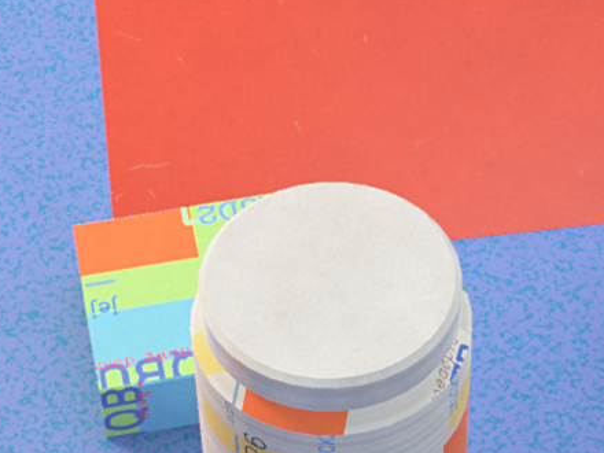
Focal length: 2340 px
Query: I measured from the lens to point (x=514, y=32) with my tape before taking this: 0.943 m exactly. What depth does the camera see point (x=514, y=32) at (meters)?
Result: 0.943 m
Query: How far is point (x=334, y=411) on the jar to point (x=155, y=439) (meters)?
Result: about 0.167 m
